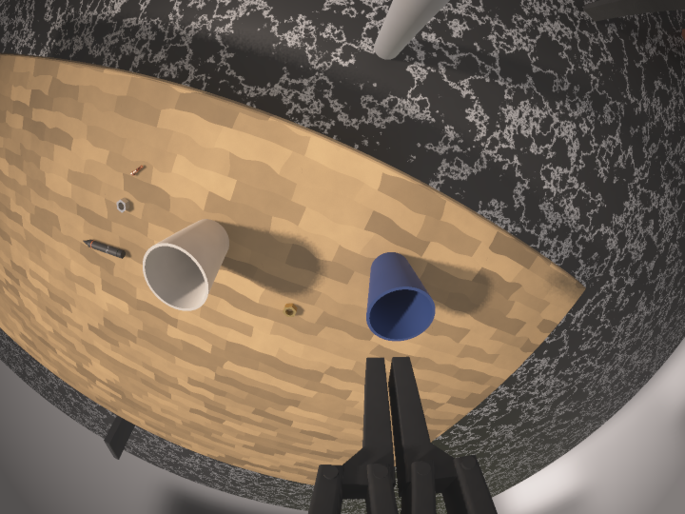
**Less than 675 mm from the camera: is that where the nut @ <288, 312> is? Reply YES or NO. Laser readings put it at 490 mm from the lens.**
YES

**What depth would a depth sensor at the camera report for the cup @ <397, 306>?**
421 mm

